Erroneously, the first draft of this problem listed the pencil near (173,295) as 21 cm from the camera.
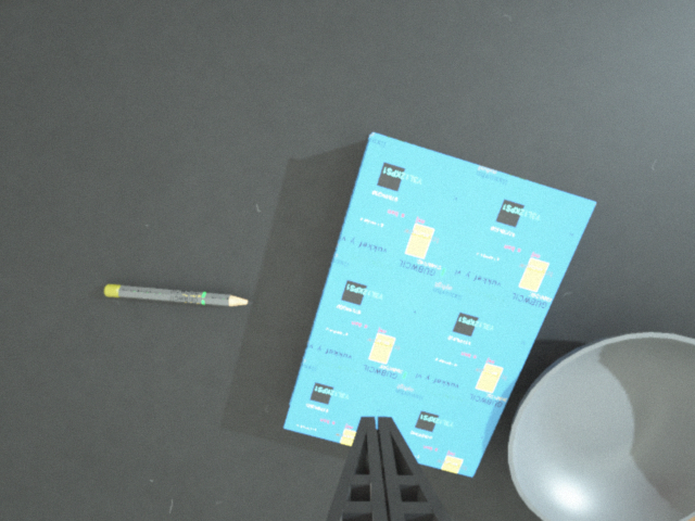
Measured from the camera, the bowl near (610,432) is 28.6 cm away.
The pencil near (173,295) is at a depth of 25.9 cm.
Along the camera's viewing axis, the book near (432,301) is 23.9 cm out.
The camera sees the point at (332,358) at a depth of 24.8 cm.
